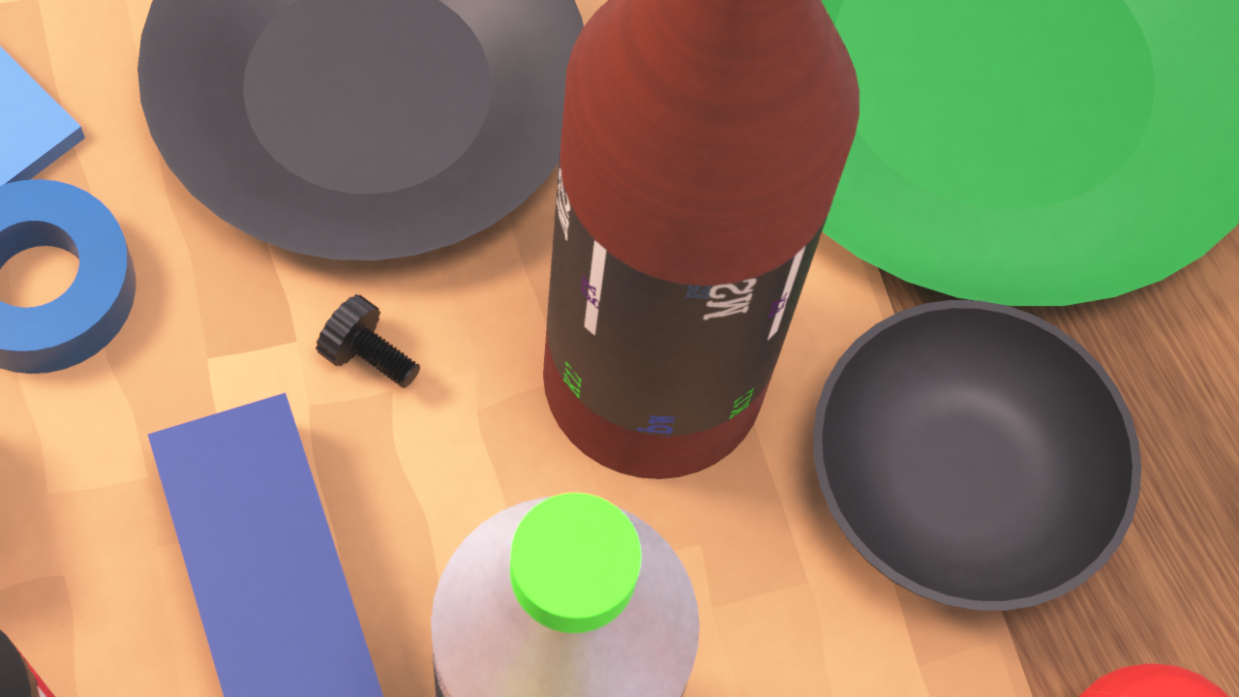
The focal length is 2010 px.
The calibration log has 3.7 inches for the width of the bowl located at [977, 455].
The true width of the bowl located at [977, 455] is 3.7 inches.
